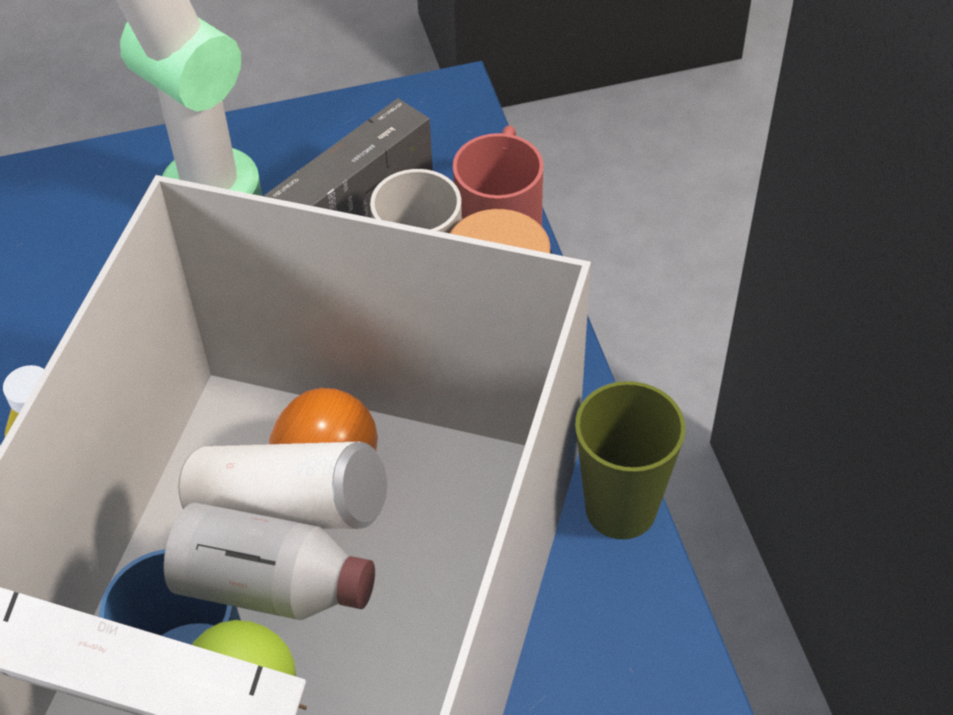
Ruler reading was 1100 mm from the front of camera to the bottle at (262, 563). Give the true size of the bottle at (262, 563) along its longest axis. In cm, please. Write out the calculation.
Depth = 110.0 cm (from the question)
Edge pixels: (167, 544), (373, 586)
Apparent size = √((373 - 167)² + (586 - 544)²) = 210 px
Focal length ≈ 1490 px
Physical size = depth × apparent size / focal length = 110.0 × 210 / 1490 = 15.5 cm
